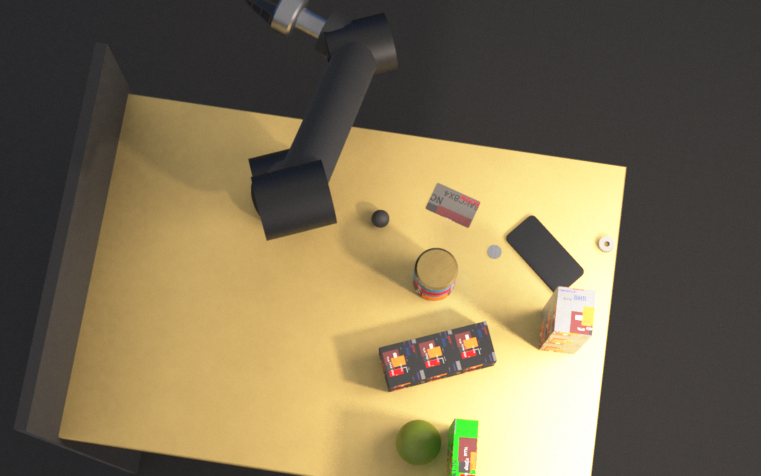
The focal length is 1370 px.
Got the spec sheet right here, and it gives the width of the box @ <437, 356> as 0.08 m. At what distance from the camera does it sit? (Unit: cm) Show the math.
True size ≈ 8.0 cm (your figure)
Edges: (432, 334), (443, 378)
Size in the image = √((443 - 432)² + (378 - 334)²) = 45 px
Depth = focal length · true size / size in the image = 1370 · 8.0 / 45 = 243.6 cm
